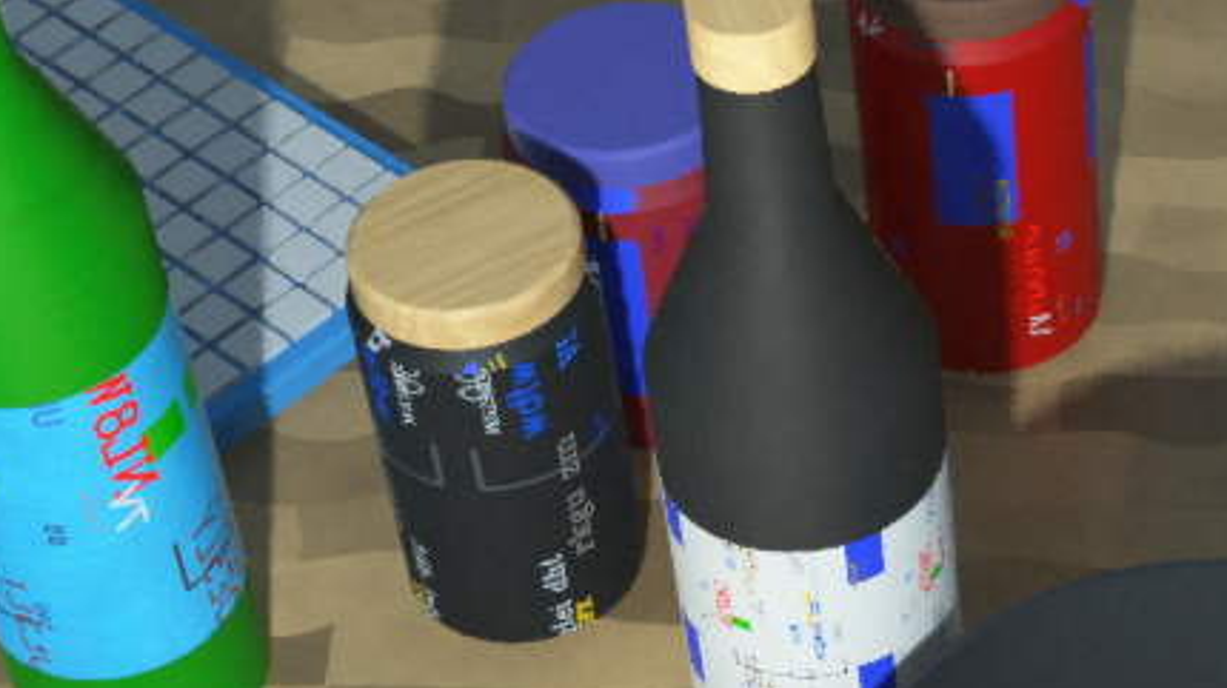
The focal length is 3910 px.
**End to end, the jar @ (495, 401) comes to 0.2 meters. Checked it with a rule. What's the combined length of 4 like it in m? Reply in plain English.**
That comes to 0.8 meters.

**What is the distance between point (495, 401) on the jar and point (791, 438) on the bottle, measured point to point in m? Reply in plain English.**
0.216 meters

